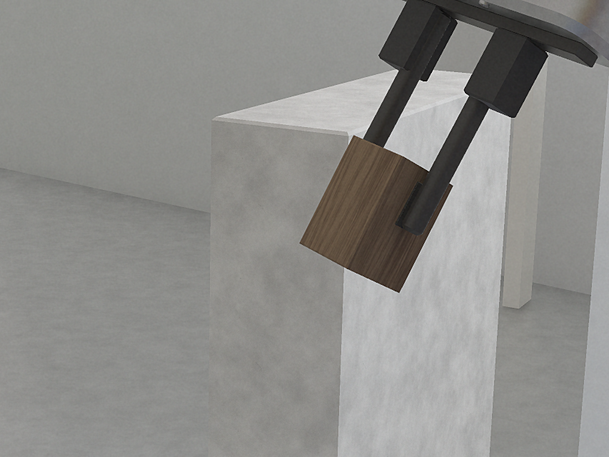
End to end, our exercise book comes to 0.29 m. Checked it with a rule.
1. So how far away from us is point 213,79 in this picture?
4.783 m
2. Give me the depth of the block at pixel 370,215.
0.624 m
